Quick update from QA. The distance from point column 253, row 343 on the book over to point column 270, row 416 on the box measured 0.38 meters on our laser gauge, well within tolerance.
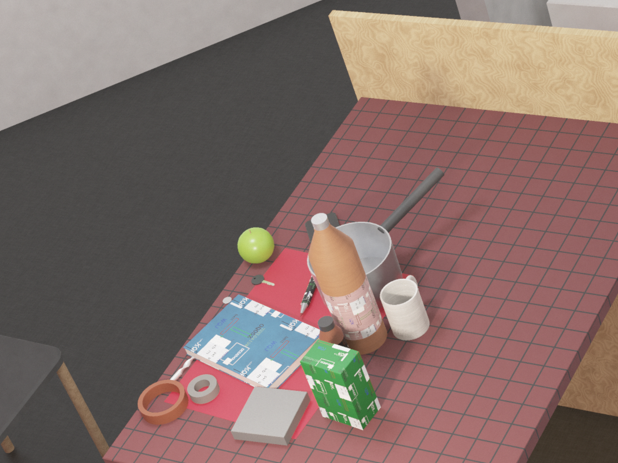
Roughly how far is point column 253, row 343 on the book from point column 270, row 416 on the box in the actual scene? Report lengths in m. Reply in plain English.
Measured point to point, point column 253, row 343 on the book and point column 270, row 416 on the box are 0.38 meters apart.
